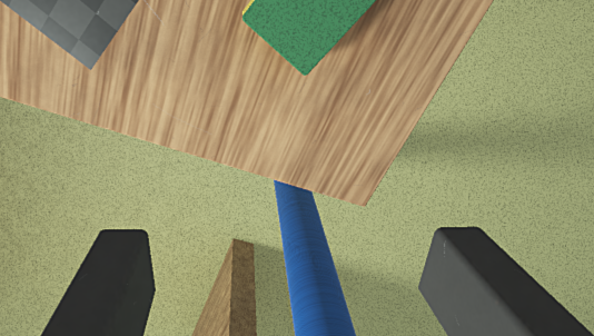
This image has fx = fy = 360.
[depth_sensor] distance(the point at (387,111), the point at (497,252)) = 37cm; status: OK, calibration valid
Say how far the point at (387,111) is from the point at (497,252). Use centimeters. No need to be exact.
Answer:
37cm
